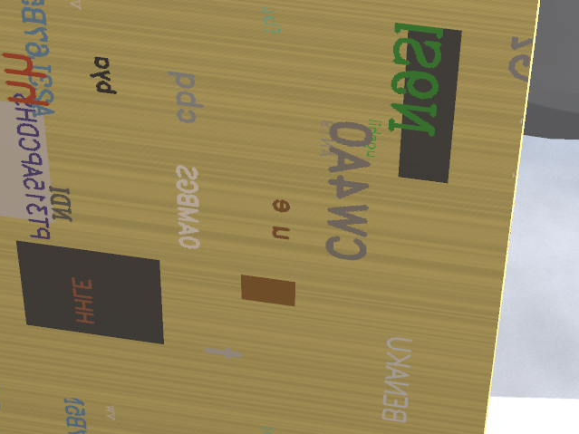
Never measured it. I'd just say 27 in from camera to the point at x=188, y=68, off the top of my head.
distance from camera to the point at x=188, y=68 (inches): 21.2
